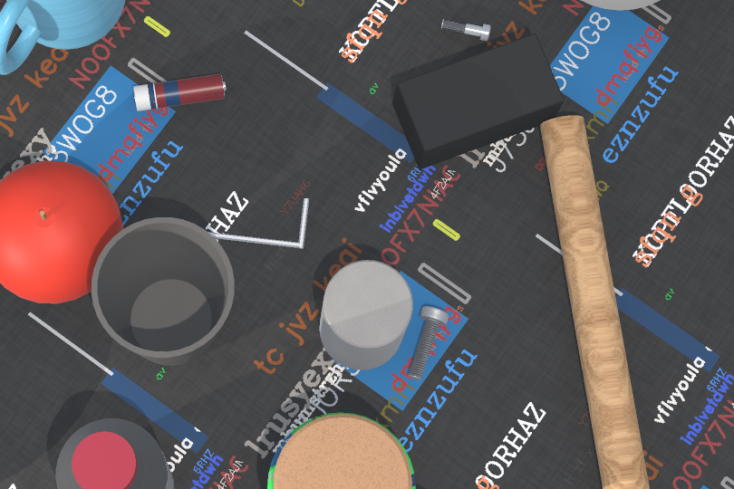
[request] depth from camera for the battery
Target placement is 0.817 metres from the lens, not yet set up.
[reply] 1.141 metres.
